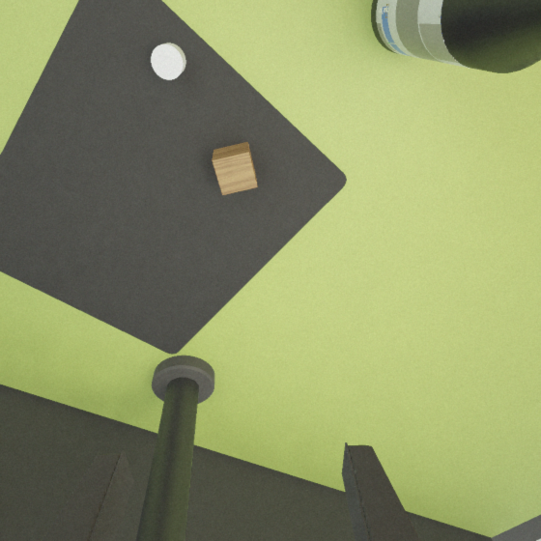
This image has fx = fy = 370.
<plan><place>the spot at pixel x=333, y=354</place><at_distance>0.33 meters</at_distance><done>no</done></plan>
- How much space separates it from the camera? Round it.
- 0.55 meters
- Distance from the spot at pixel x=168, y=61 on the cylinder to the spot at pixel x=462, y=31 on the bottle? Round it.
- 0.22 meters
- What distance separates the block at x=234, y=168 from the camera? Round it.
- 0.35 meters
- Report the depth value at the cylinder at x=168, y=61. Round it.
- 0.3 meters
